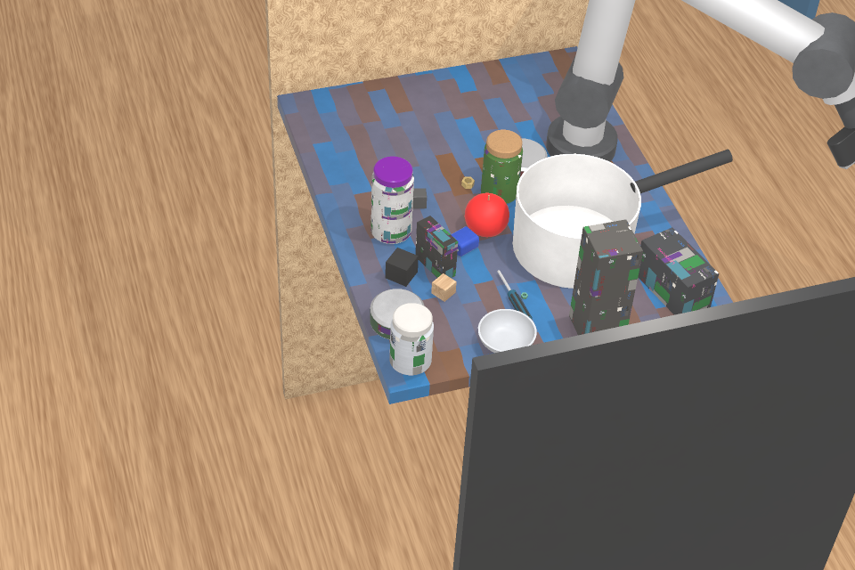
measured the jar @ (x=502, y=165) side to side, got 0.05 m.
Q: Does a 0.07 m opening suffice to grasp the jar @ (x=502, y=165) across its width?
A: yep
